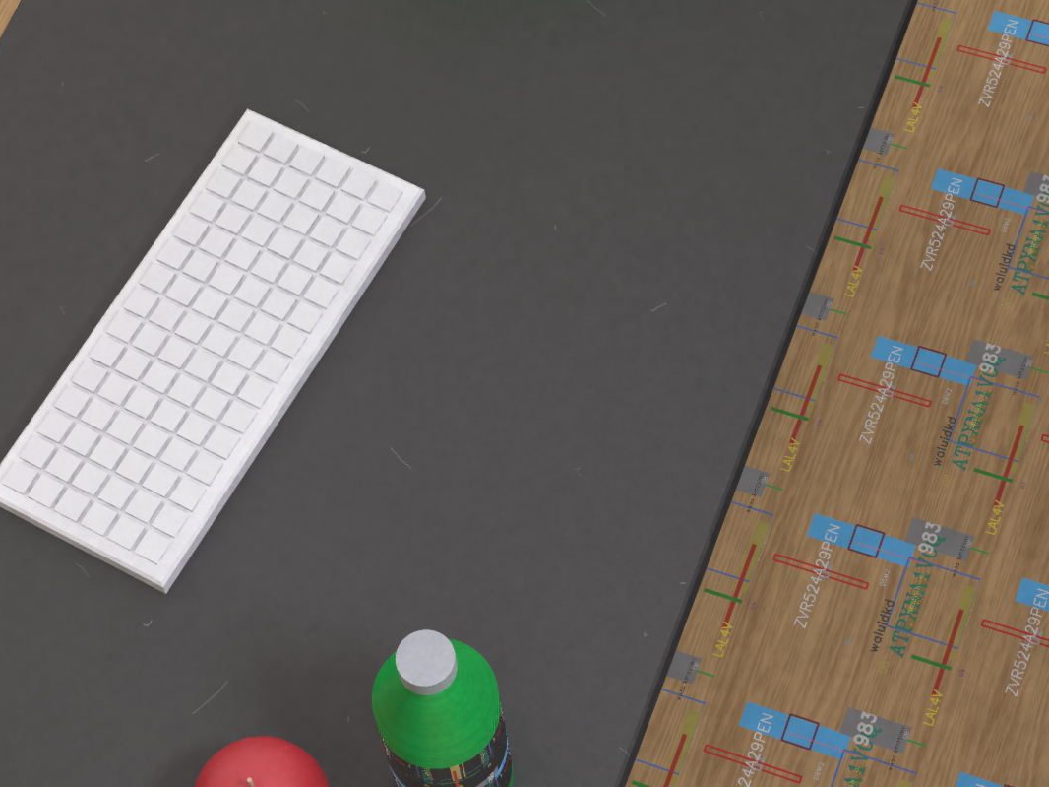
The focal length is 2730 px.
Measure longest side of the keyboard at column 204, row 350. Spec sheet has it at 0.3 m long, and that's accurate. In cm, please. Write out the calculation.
Actual size ≈ 30.0 cm (as stated)
No estimate is needed, so the answer is 30.0 cm.
